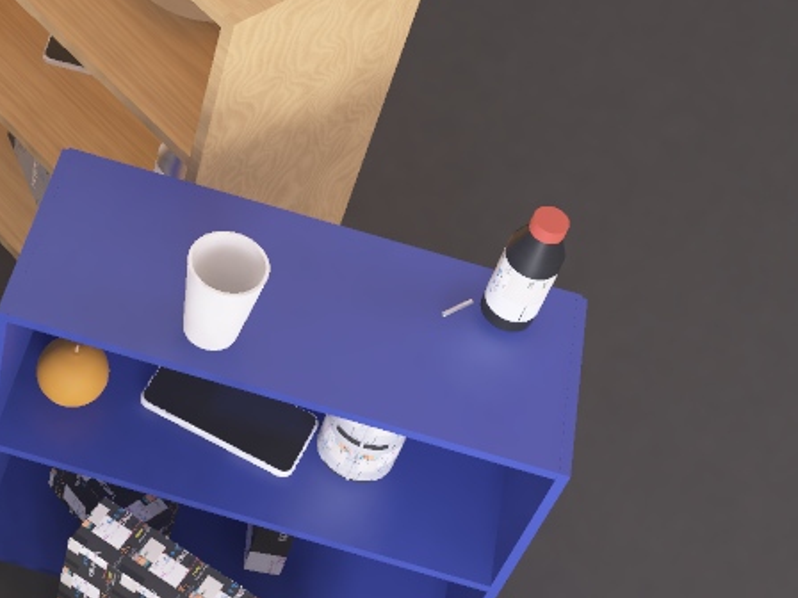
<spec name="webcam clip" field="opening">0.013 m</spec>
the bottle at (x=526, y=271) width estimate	0.05 m
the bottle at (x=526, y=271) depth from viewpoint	1.41 m
